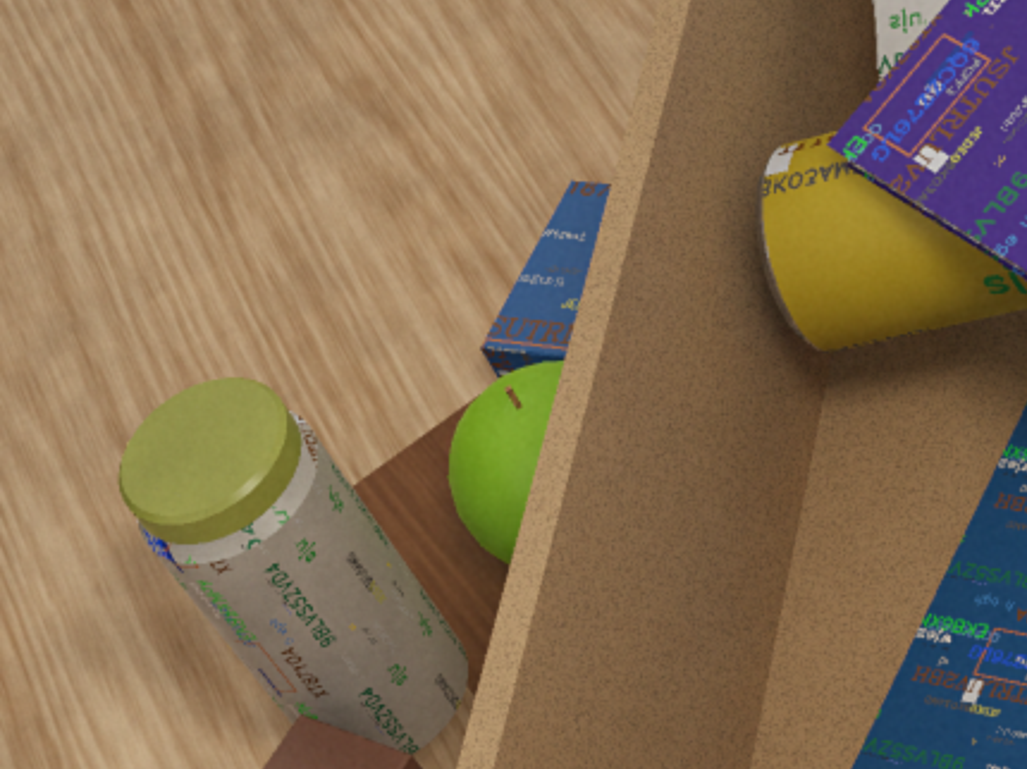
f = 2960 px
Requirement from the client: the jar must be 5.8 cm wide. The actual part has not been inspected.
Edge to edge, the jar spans 6.3 cm.
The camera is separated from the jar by 96.8 cm.
